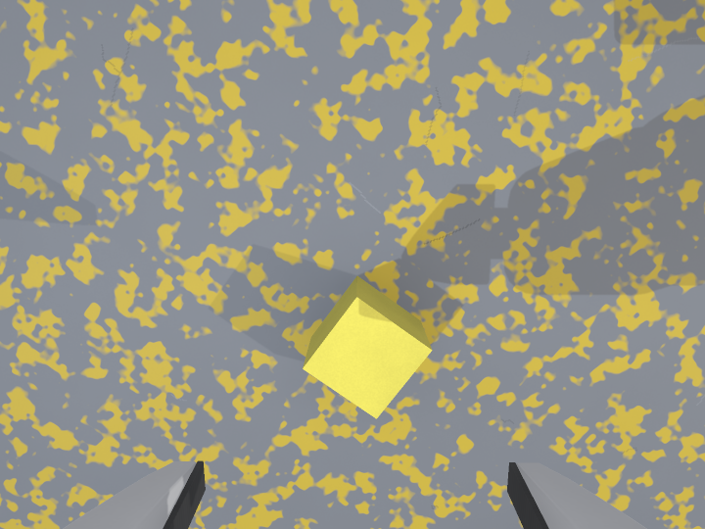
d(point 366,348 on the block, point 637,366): 13cm
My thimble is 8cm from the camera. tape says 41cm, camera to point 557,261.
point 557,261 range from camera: 41cm
